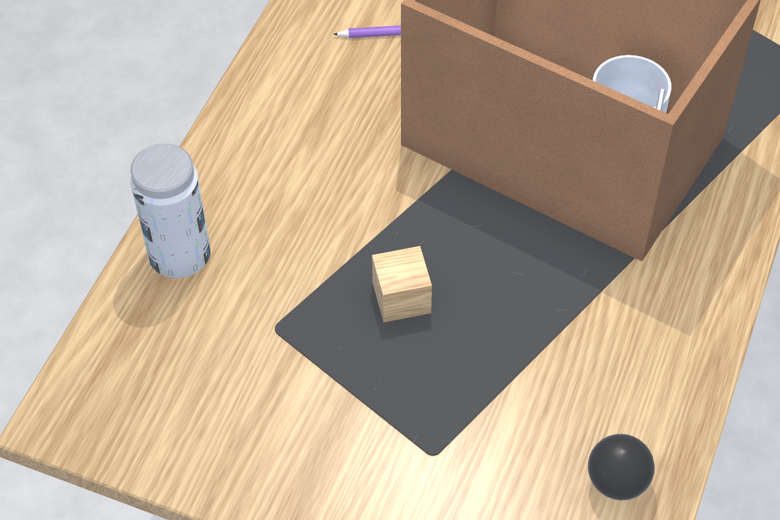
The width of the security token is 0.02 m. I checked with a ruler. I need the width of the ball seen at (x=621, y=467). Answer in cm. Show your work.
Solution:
Distance ≈ 137.9 cm
Edges: (597, 443), (644, 490)
Size in pixels = √((644 - 597)² + (490 - 443)²) = 66 px
Focal length ≈ 1490 px
True size = distance × size in pixels / focal length = 137.9 × 66 / 1490 = 6.1 cm
